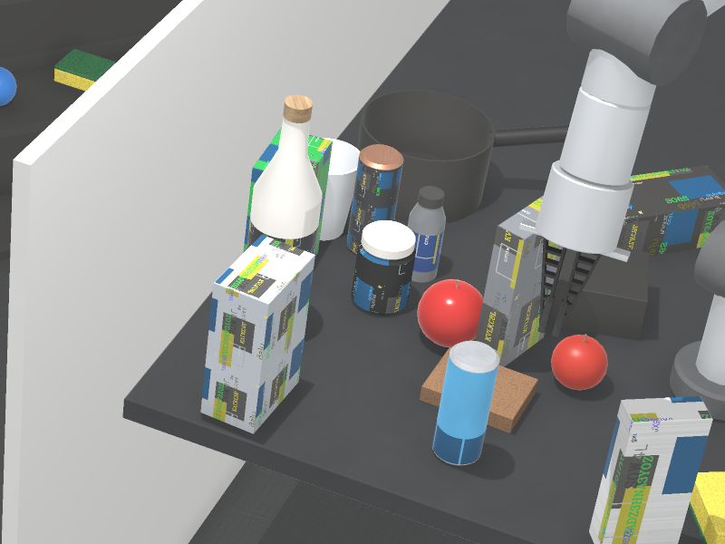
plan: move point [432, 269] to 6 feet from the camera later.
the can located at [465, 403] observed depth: 7 feet.
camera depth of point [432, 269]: 8 feet.
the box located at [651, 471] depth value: 7 feet.
